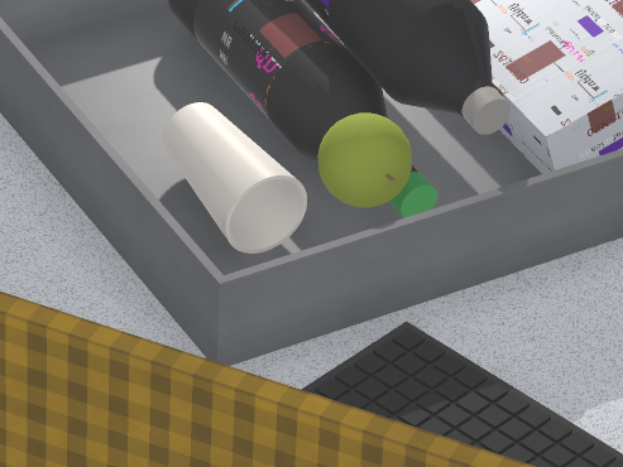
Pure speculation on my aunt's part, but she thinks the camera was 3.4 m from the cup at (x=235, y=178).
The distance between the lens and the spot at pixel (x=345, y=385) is 3.15 m.
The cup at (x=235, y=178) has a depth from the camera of 3.25 m.
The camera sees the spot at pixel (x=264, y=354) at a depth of 3.19 m.
